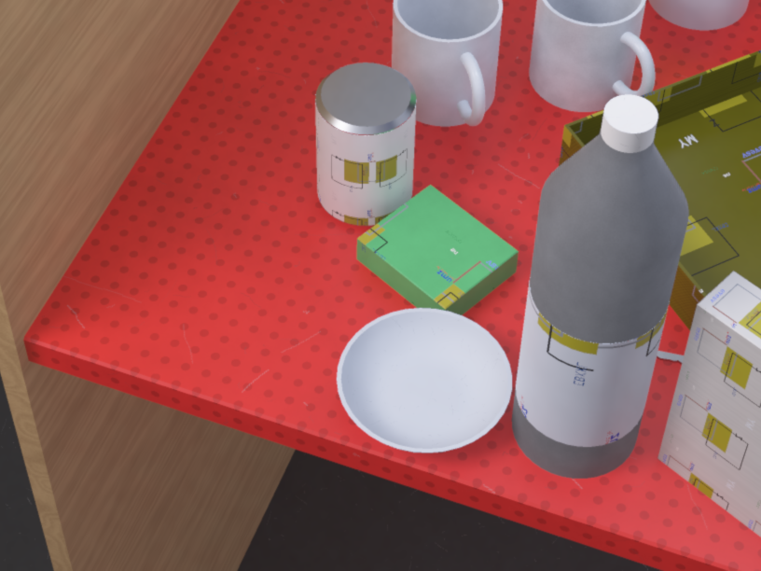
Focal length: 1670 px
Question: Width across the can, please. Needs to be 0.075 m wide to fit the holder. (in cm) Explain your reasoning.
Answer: Depth: about 123.2 cm
Edge pixels: (316, 144), (413, 144)
Span in pixels = 413 - 316 = 97 px
Real span = depth * span in pixels / focal length = 123.2 * 97 / 1670 = 7.2 cm
